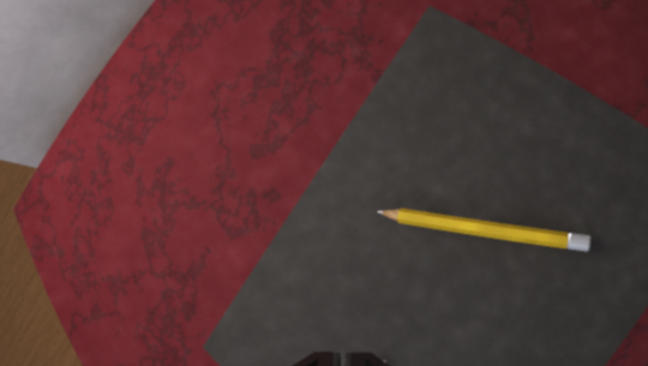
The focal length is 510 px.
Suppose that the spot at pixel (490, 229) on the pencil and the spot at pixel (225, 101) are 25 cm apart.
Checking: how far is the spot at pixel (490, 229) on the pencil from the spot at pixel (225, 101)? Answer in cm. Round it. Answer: 25 cm
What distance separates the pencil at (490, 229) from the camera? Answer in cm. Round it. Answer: 32 cm
